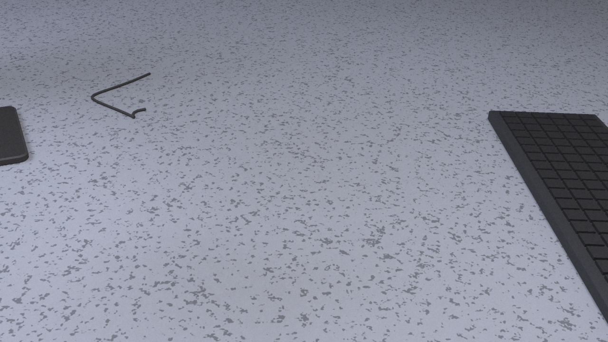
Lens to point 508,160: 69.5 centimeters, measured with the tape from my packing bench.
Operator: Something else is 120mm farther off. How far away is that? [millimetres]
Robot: 815
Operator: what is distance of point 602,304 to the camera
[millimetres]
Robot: 472
